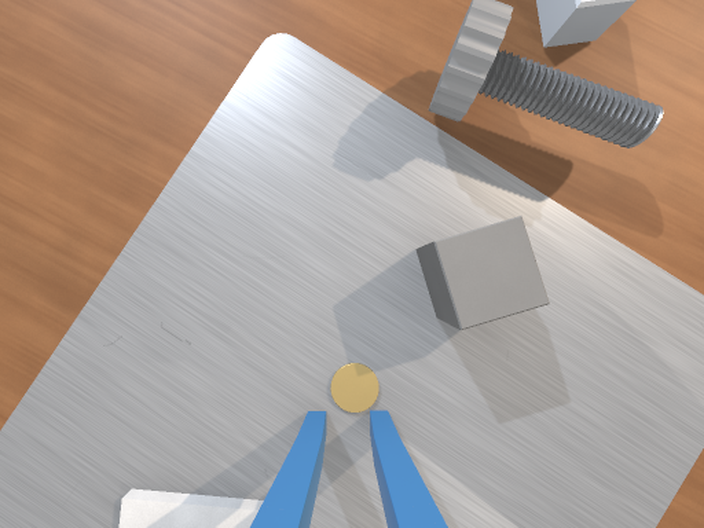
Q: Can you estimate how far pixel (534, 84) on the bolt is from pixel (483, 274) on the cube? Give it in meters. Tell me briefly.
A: Roughly 0.091 m in a straight line.
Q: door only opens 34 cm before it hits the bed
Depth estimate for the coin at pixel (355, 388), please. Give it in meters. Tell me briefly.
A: Depth: 0.163 m.
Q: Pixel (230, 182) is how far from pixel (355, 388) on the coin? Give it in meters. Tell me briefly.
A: Just about 0.131 m.
